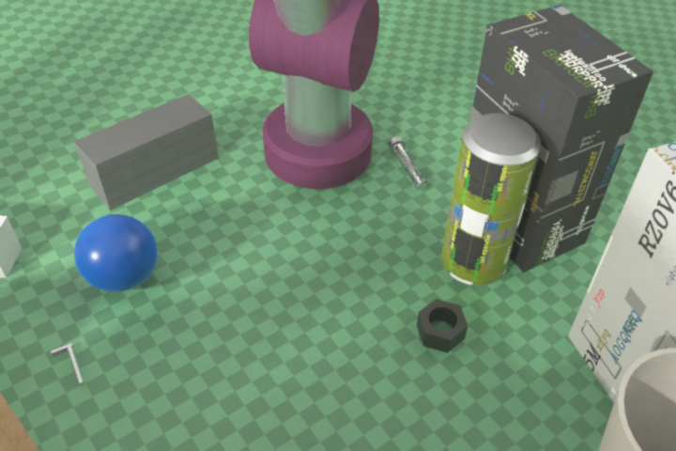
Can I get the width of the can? 0.051 meters
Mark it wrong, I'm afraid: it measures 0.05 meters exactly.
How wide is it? 0.05 meters
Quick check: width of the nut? 0.035 meters
